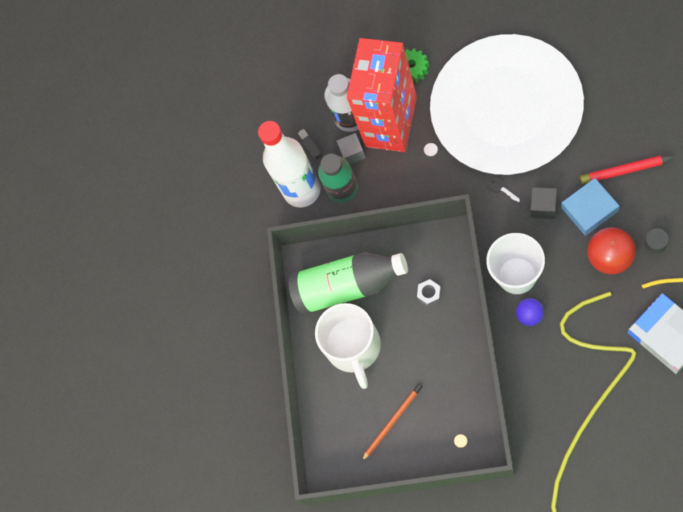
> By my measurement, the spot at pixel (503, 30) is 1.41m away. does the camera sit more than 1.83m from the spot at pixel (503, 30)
No.
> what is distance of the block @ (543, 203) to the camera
1.32m.
